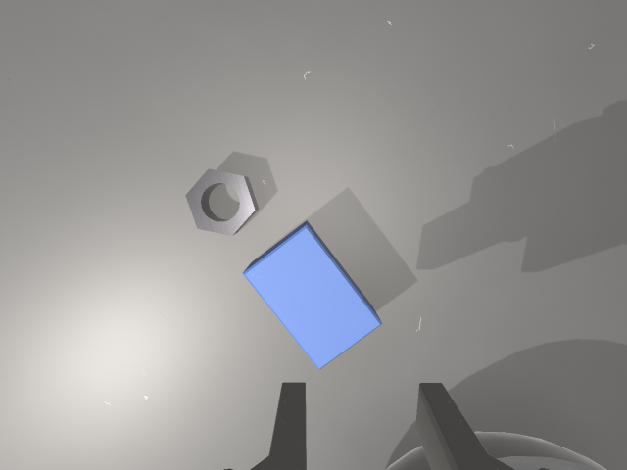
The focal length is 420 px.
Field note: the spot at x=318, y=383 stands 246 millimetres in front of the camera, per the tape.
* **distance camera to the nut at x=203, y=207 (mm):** 221
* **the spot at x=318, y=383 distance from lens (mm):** 246
